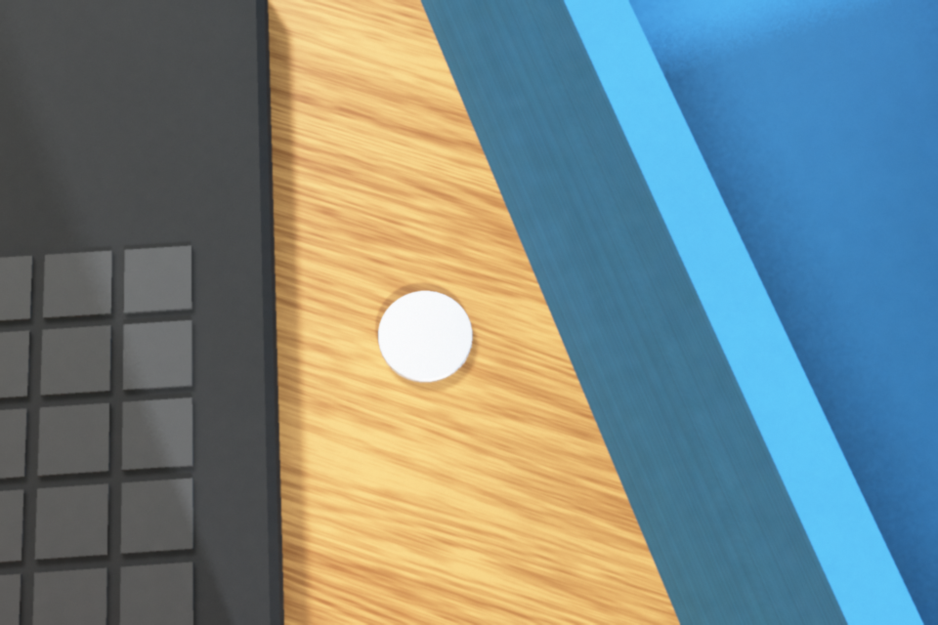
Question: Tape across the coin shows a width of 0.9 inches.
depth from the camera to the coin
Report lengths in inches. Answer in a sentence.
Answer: The depth is 13.3 inches.

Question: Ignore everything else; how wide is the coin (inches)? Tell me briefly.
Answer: 0.9 inches wide.

